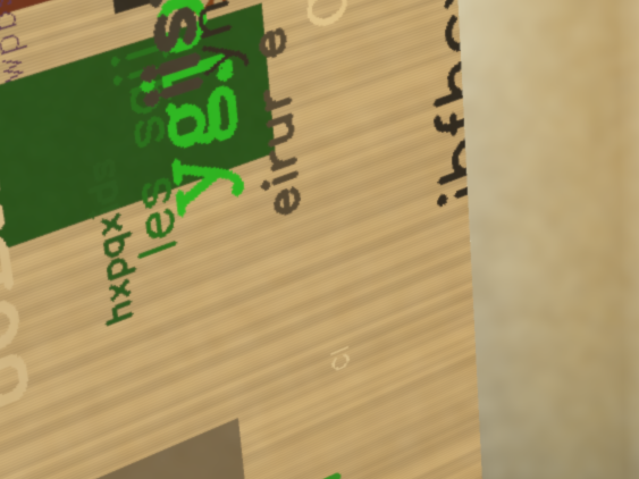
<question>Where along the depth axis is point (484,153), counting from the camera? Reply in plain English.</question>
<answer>Measured from the camera, point (484,153) is 0.284 meters away.</answer>
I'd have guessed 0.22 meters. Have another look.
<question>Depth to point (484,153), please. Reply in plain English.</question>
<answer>The distance between the lens and point (484,153) is 0.284 meters.</answer>
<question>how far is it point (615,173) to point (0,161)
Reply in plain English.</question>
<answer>The Euclidean distance from point (615,173) to point (0,161) measures 0.11 meters.</answer>
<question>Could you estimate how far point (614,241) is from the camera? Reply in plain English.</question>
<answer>The depth of point (614,241) is 0.297 meters.</answer>
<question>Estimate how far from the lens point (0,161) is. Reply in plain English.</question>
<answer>Along the camera's viewing axis, point (0,161) is 0.211 meters out.</answer>
